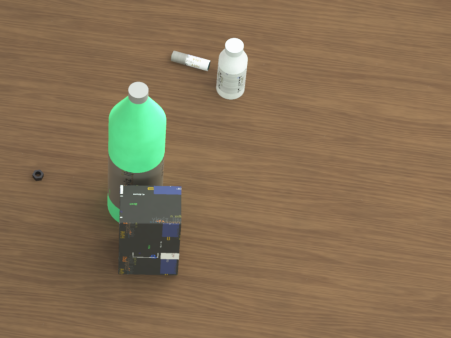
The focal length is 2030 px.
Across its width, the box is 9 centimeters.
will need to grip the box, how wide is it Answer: The physical width of the box comes out to 9 centimeters.
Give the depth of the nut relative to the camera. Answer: Relative to the camera, the nut sits at a depth of 319 centimeters.
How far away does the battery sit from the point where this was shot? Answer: The camera is separated from the battery by 330 centimeters.
